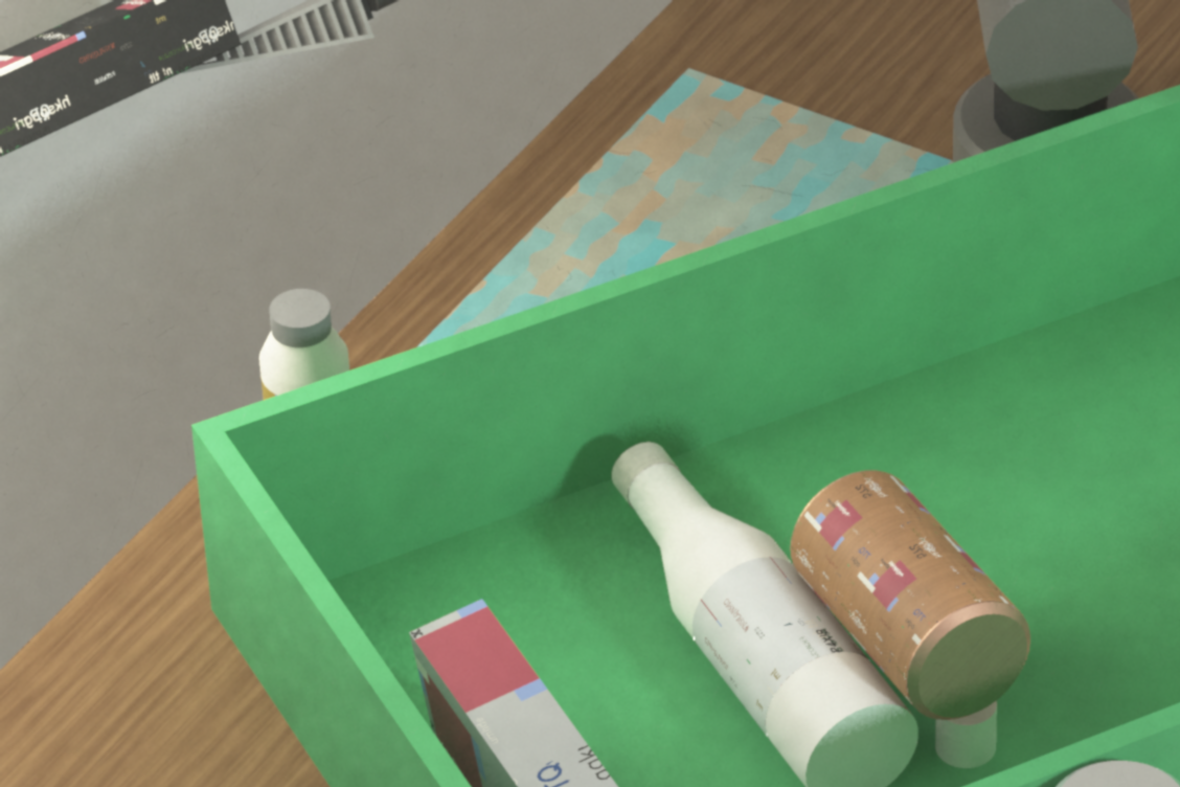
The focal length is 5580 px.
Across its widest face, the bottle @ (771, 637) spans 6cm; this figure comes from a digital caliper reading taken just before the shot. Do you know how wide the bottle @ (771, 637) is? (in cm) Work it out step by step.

Physical size = 6.0 cm (as stated)
No estimate is needed, so the answer is 6.0 cm.
